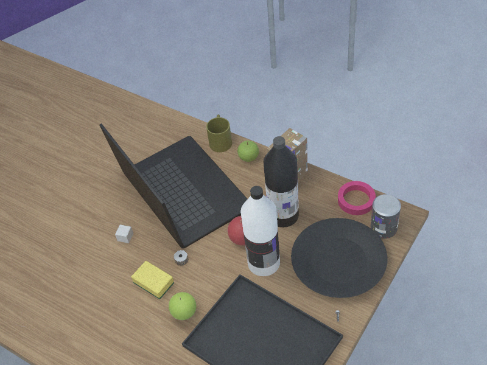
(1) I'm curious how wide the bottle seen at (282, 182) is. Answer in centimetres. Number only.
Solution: 8
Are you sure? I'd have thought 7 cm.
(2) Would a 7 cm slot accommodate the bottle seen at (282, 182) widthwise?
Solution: nope
